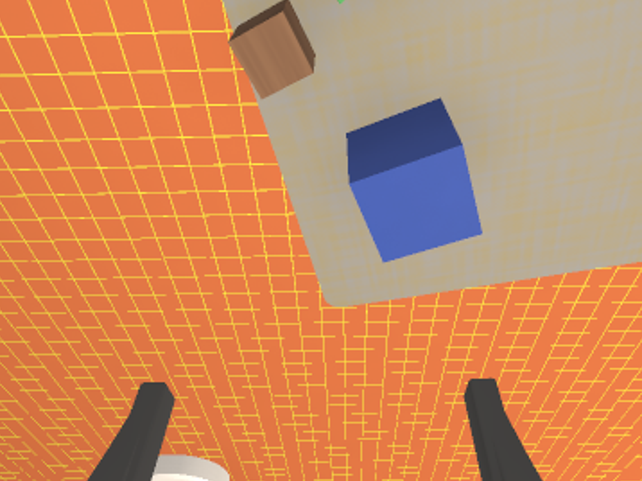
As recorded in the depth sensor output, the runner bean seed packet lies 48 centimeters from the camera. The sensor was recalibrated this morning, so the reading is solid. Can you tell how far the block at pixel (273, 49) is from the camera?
15.7 centimeters

